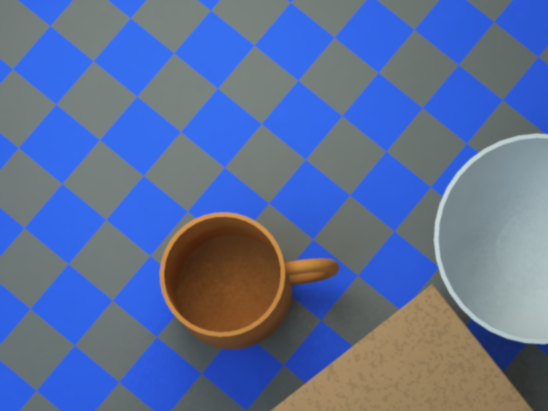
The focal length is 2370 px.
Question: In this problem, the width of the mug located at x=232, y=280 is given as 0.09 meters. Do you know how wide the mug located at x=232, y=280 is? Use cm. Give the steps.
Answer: Physical size = 9.0 cm, as given
No estimate is needed, so the answer is 9.0 cm.
